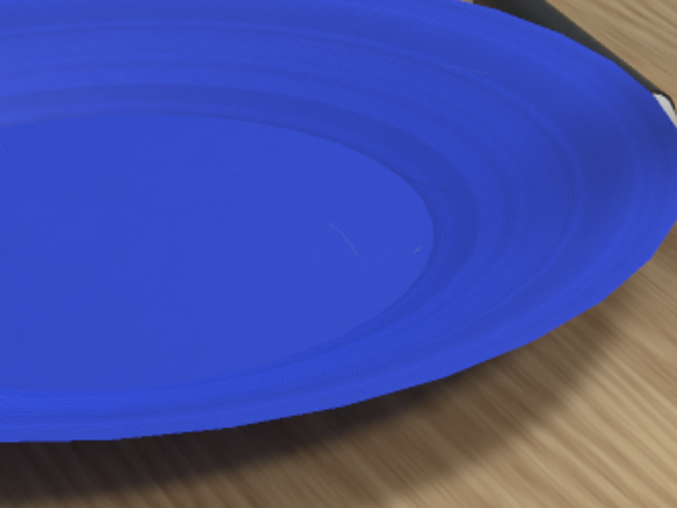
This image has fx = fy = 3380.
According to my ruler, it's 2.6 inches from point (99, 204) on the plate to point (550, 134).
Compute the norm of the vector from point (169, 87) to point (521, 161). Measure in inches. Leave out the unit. 2.6
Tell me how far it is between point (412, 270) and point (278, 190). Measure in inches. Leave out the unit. 1.4
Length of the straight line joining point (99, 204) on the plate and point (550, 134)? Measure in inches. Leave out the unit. 2.6
